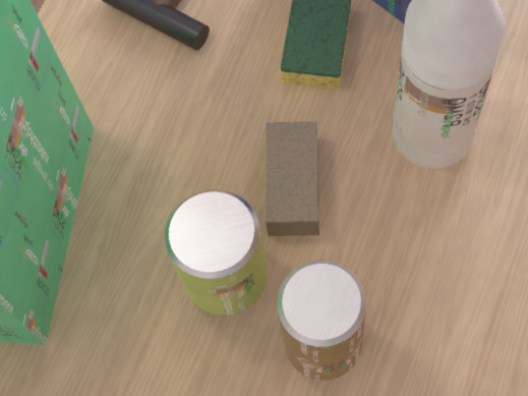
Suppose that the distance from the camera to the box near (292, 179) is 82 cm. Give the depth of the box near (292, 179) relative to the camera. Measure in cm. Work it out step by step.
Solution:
Distance from the camera = 82.0 cm, as given
So the depth is 82.0 cm.
